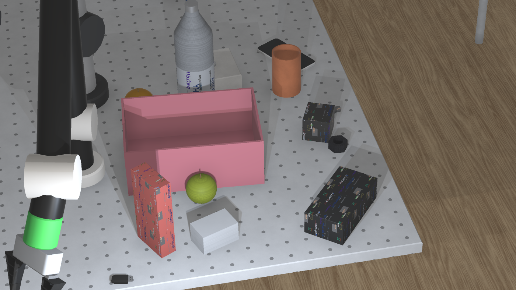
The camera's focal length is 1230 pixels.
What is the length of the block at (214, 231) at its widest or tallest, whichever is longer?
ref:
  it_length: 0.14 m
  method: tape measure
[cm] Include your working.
Actual size ≈ 14.0 cm (as stated)
Answer: 14.0 cm
